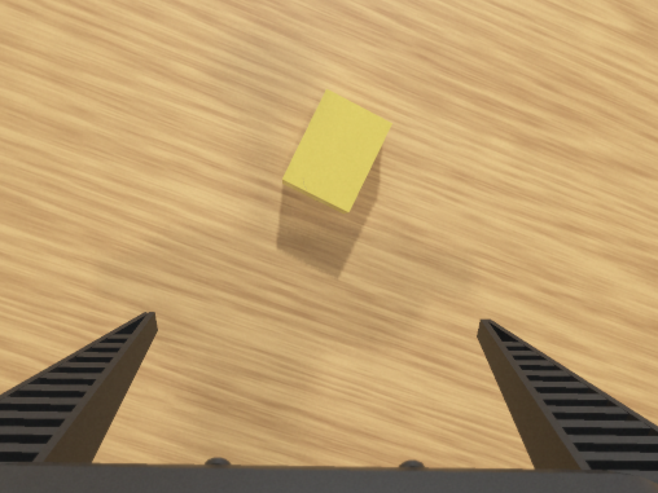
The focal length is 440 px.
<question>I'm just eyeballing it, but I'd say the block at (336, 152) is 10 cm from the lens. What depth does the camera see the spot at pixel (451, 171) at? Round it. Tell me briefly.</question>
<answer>The spot at pixel (451, 171) sits about 22 cm away.</answer>
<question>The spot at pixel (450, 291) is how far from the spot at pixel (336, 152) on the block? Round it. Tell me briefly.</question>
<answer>That's roughly 9 cm.</answer>
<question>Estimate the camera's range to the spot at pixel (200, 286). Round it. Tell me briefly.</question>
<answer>Approximately 21 cm.</answer>
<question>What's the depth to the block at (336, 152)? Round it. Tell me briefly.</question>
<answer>Its depth is about 19 cm.</answer>
